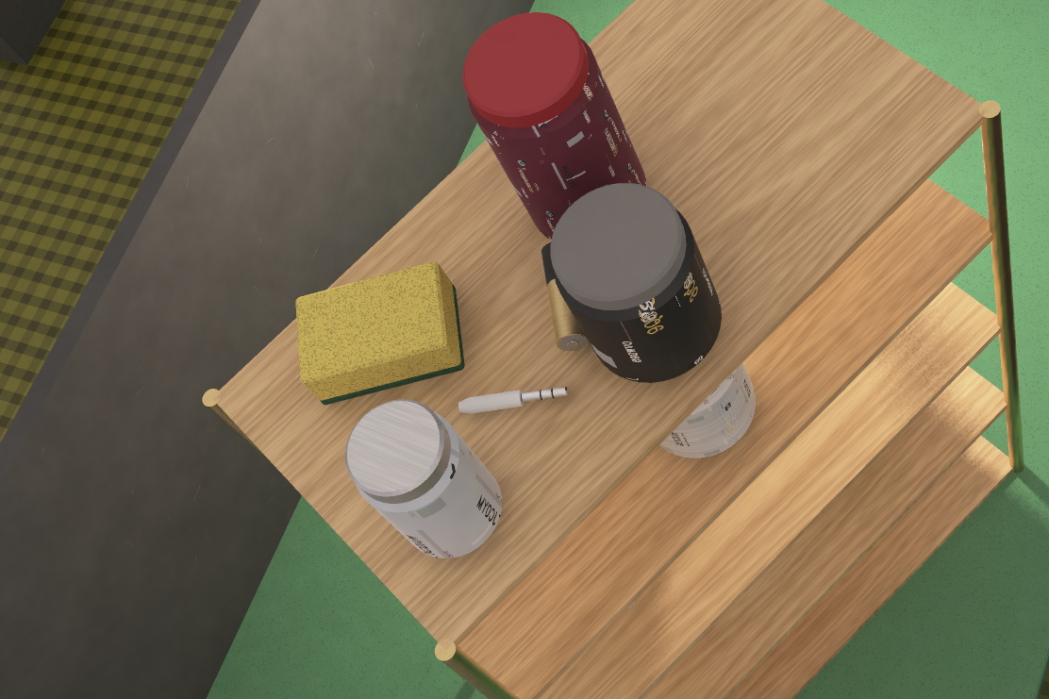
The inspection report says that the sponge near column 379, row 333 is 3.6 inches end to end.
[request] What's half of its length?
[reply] 1.8 inches
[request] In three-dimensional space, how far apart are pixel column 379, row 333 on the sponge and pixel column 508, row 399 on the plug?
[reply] ~3.2 inches
